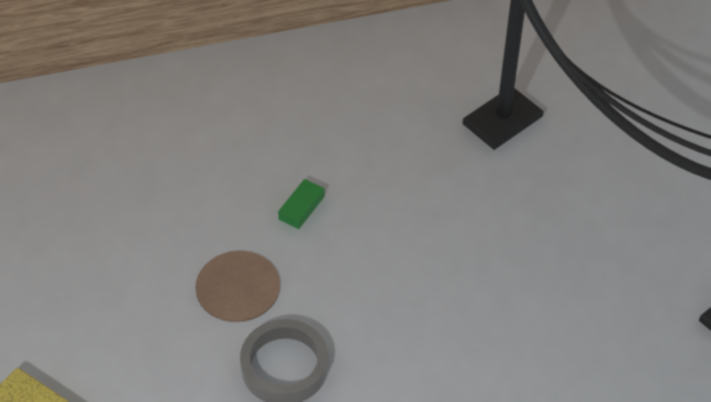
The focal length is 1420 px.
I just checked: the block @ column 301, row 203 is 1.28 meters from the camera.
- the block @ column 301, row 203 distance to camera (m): 1.28
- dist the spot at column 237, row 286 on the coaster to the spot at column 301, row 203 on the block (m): 0.1
